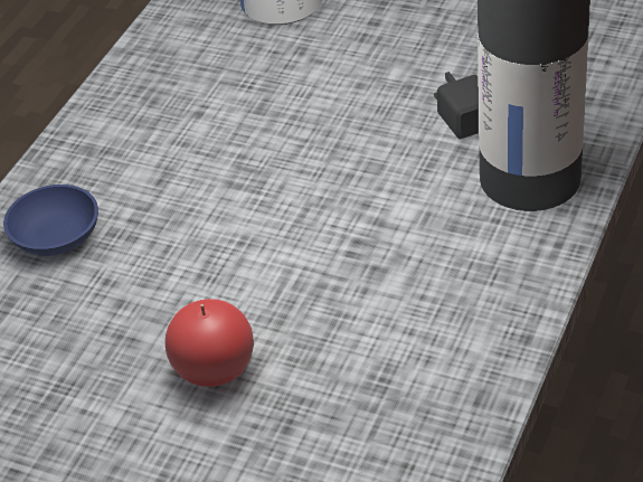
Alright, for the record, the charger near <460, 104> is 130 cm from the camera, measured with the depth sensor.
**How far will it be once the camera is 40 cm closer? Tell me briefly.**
That comes to 90 cm.

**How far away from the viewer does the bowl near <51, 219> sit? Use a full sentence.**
Seen from the camera, the bowl near <51, 219> lies at a depth of 127.9 cm.

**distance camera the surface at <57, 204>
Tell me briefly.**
The depth at the surface at <57, 204> is 128.3 cm.

